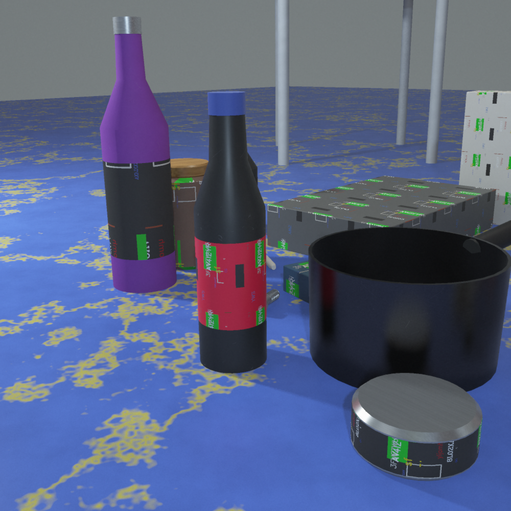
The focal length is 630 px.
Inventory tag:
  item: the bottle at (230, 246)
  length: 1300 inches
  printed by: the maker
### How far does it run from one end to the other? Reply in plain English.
I think there's been a mix-up: it looks like 9.1 inches, not 1300 inches.

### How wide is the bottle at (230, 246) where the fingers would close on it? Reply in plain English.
About 2.3 inches.

